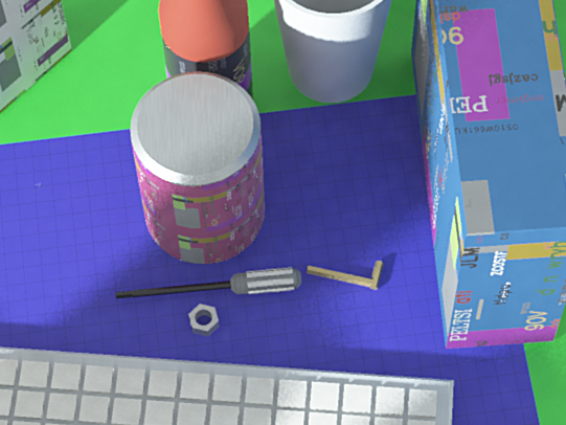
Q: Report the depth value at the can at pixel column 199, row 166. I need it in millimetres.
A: 1007 mm
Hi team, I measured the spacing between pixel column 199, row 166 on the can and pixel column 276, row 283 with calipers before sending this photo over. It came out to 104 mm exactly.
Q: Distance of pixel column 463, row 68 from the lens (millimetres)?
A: 934 mm
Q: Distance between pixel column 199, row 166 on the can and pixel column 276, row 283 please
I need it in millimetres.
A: 104 mm
